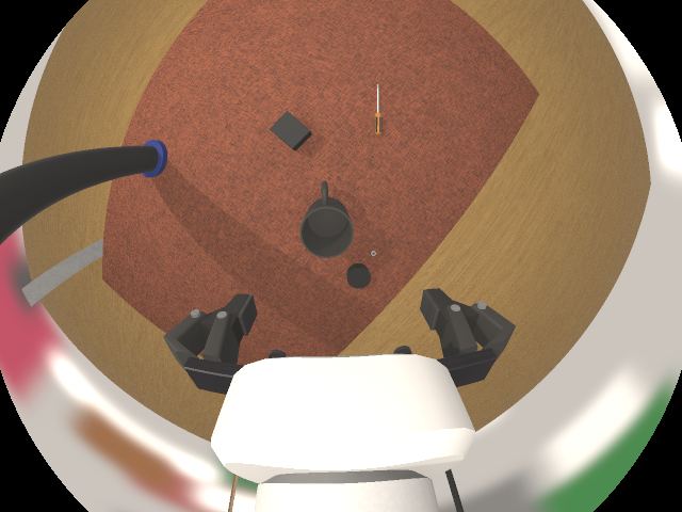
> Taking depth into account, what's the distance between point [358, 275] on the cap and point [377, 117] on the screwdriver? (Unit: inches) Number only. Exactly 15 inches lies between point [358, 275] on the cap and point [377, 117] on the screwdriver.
15
